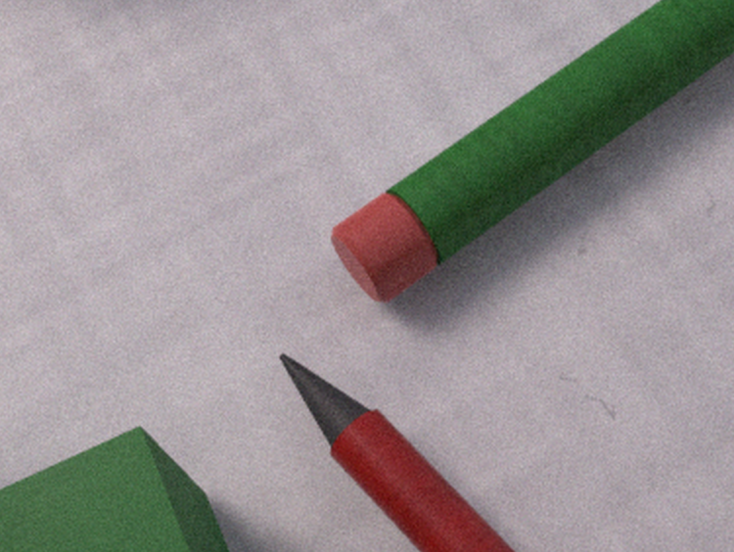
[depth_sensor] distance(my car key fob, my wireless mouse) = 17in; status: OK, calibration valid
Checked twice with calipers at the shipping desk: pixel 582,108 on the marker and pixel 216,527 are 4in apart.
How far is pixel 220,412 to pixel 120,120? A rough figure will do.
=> I get 3in.
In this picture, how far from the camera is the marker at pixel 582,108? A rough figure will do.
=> 8in from the camera.
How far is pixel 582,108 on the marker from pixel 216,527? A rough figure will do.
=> 4in
